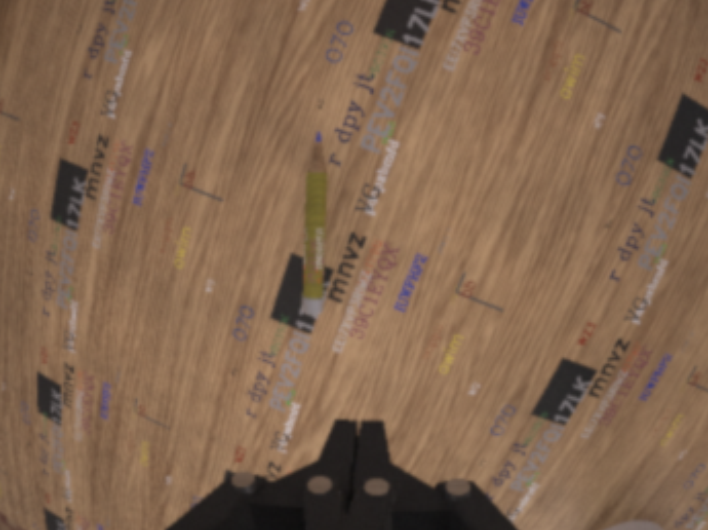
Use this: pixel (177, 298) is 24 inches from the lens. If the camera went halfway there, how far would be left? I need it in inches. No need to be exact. 12 inches
